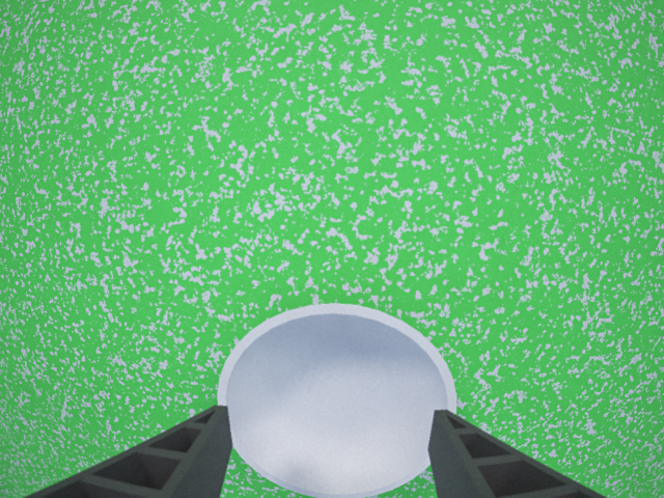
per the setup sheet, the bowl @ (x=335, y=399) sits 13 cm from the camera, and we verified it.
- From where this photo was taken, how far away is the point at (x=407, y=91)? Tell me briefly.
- 11.3 cm.
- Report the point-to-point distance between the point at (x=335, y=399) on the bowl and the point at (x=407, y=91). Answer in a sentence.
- I get 10.2 cm.
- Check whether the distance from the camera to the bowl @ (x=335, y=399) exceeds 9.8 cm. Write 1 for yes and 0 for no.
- 1
